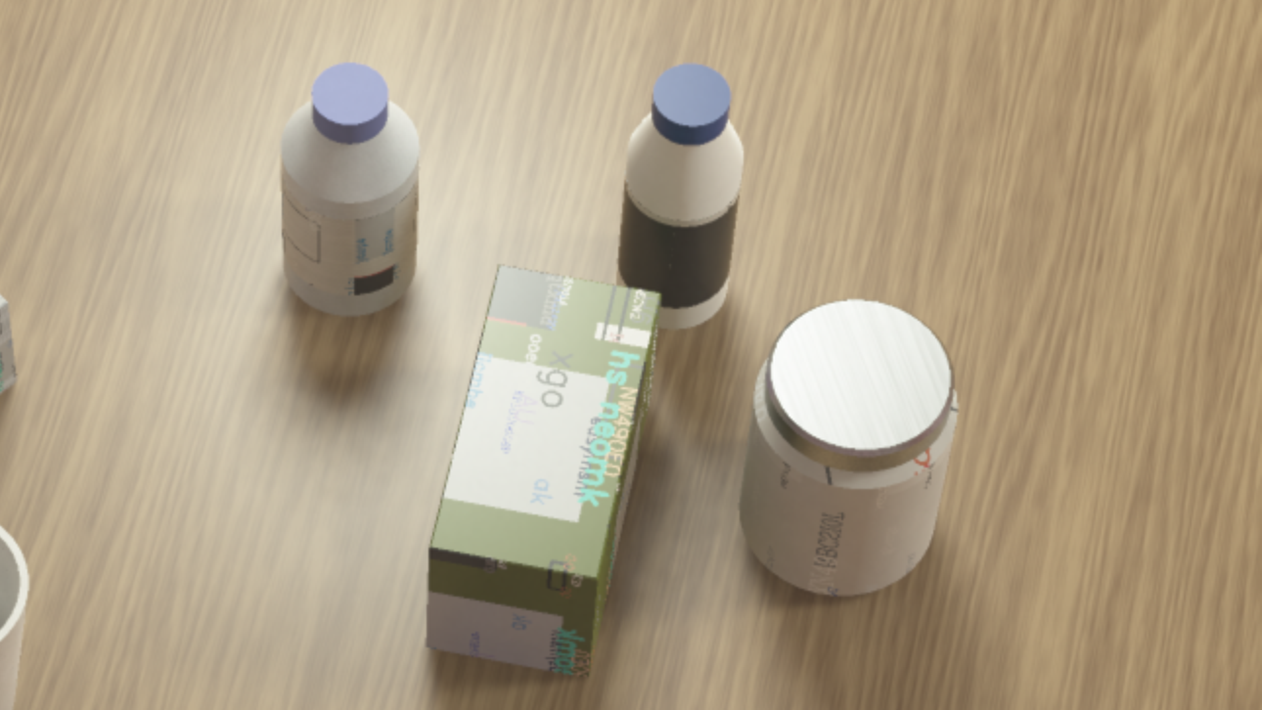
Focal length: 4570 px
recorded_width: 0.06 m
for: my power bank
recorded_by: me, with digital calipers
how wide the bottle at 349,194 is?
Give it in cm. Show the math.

Depth ~ 180.9 cm
Edge pixels: (282, 189), (417, 189)
Size in the image = 417 - 282 = 135 px
Physical size = depth * size in the image / focal length = 180.9 * 135 / 4570 = 5.3 cm
